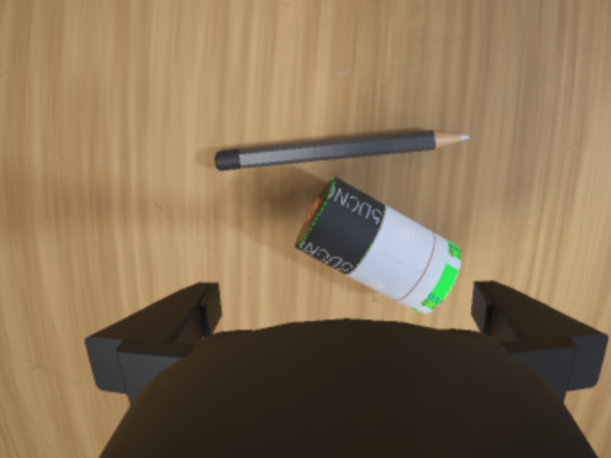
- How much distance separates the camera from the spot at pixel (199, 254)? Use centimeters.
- 21.9 centimetres
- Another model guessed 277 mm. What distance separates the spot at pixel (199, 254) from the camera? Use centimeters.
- 21.9 centimetres
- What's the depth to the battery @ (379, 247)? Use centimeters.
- 18.1 centimetres
